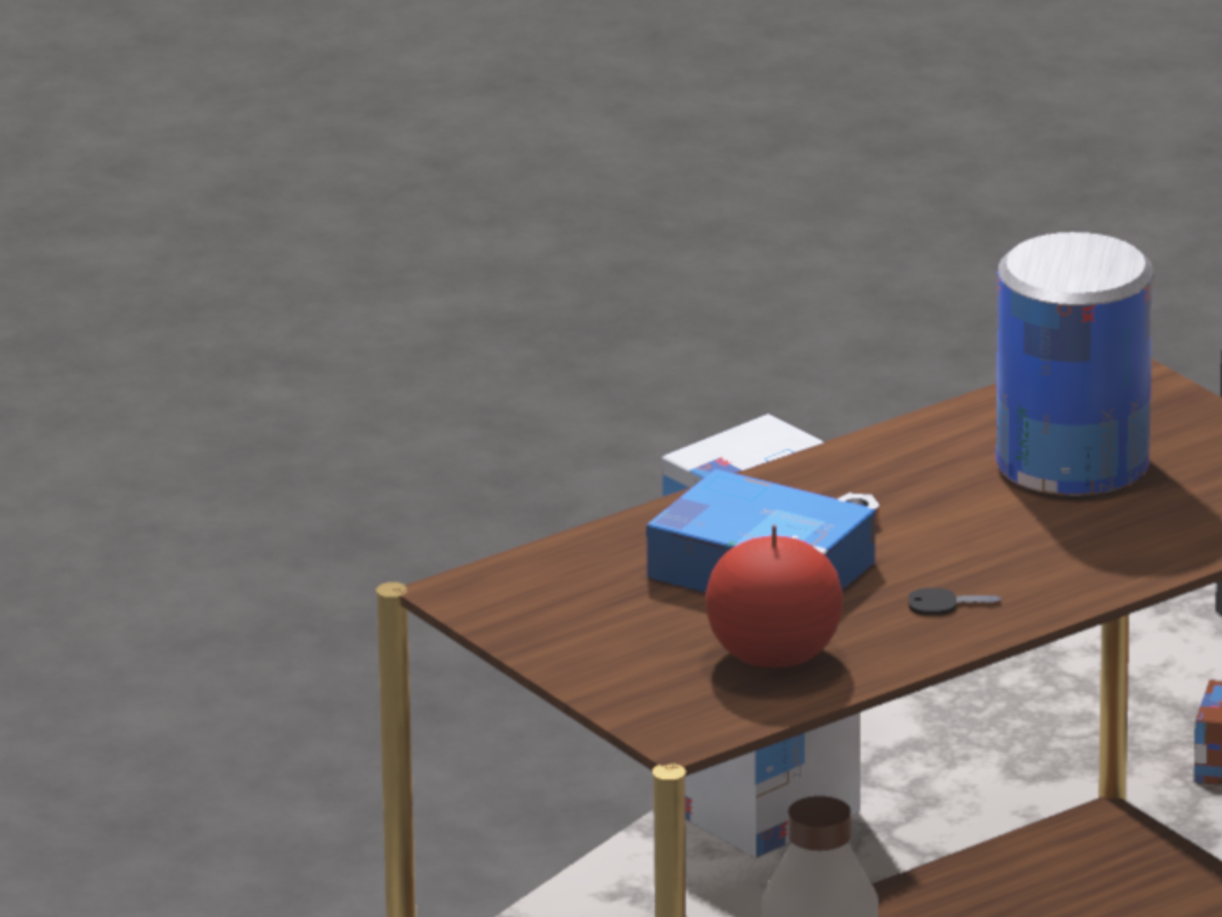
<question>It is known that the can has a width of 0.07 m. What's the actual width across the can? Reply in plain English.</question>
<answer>You said it's 0.07 m.</answer>
